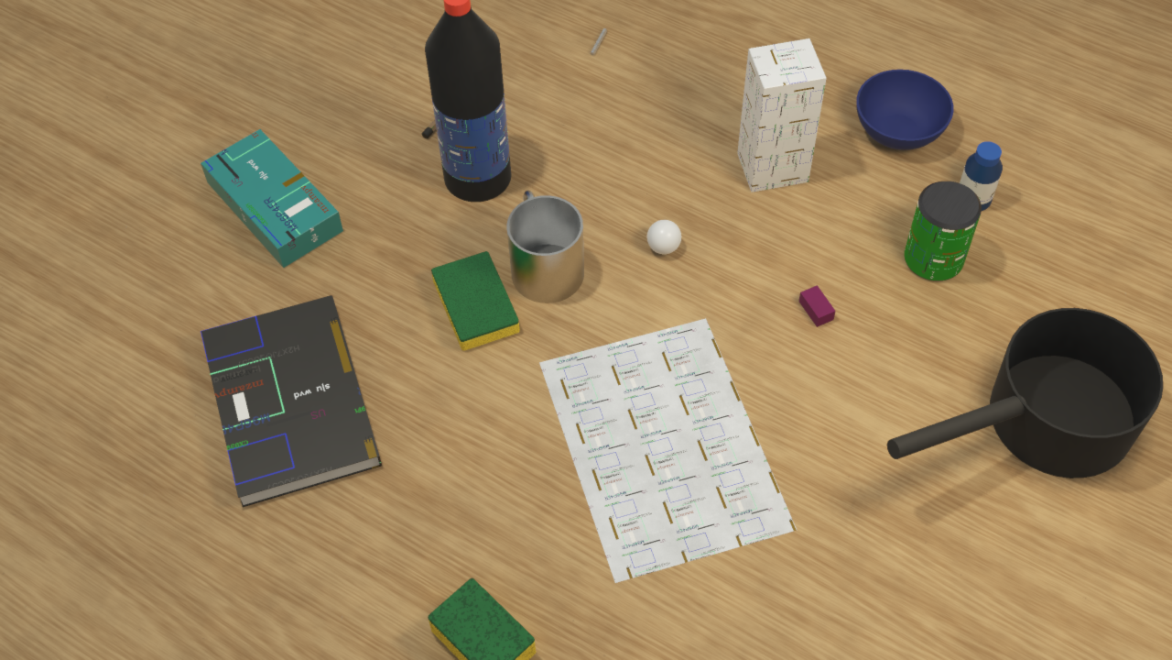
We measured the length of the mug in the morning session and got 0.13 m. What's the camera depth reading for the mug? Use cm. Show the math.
Real span = 13.0 cm (as stated)
Edges: (543, 196), (547, 303)
Span in pixels = √((547 − 543)² + (303 − 196)²) = 107 px
Focal length ≈ 1450 px
Distance from the camera = focal length × real span / span in pixels = 1450 × 13.0 / 107 = 176.2 cm
